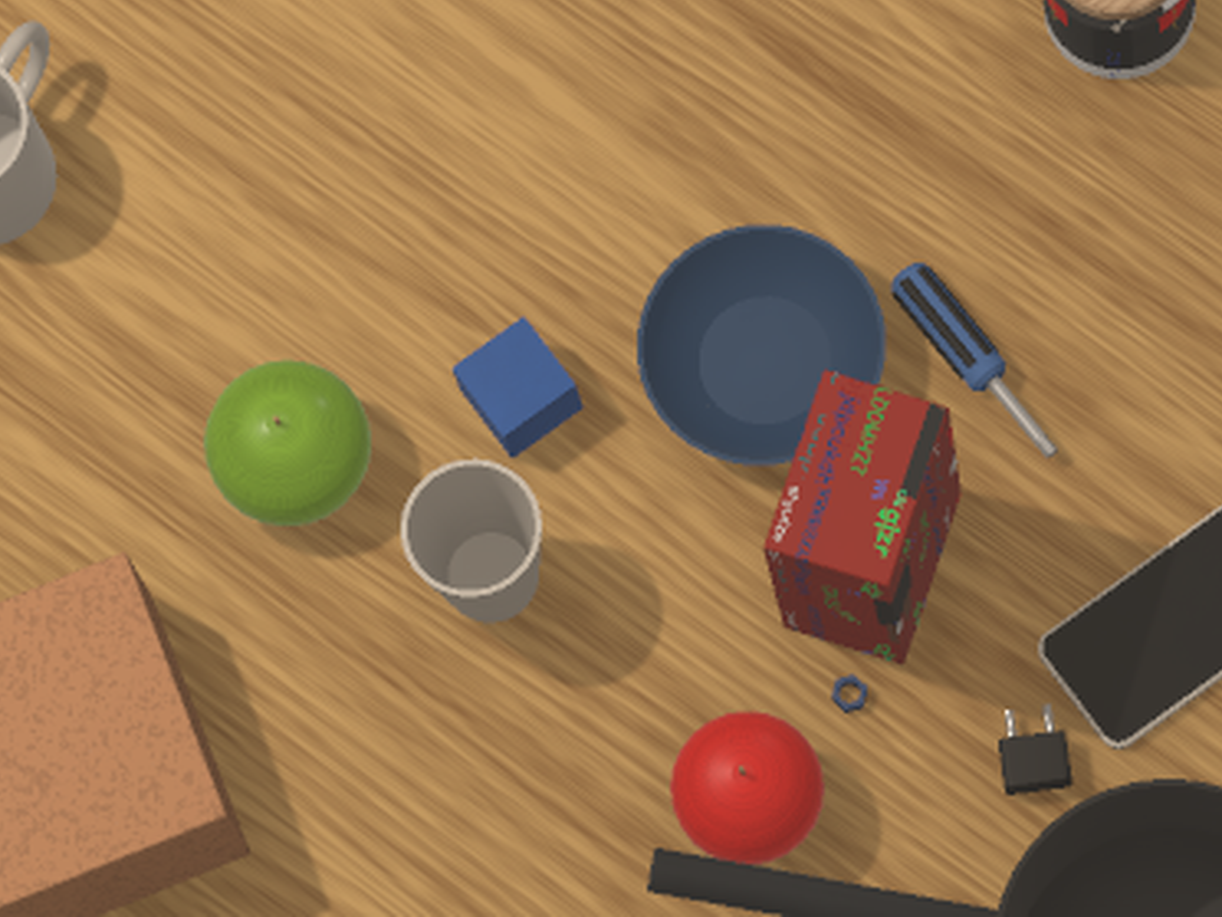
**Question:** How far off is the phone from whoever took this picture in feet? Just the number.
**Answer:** 11.9

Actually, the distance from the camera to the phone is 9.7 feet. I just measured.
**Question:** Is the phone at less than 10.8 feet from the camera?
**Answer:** Yes

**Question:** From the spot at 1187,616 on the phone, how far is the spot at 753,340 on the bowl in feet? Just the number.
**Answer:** 0.7

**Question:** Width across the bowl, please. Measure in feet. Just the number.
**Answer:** 0.3

